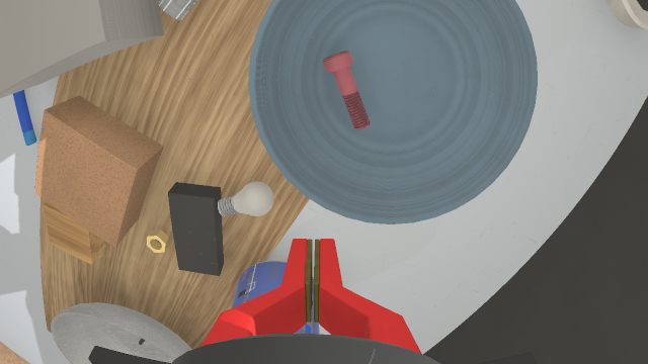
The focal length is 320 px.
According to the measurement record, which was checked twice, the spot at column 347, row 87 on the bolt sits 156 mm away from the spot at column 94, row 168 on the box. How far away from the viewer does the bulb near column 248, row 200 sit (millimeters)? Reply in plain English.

In camera coordinates, the bulb near column 248, row 200 has a depth of 192 mm.

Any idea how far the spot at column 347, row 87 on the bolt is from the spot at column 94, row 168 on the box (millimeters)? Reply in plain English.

The segment joining the spot at column 347, row 87 on the bolt and the spot at column 94, row 168 on the box has a length of 156 mm.

